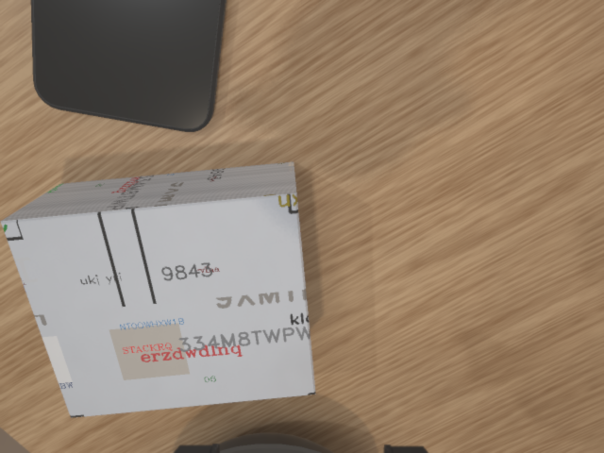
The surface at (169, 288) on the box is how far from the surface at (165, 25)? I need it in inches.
Approximately 4.3 in.
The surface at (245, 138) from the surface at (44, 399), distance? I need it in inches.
Approximately 7.7 in.
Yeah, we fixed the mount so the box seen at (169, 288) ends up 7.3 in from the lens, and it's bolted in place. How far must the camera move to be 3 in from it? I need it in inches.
4.3 in.
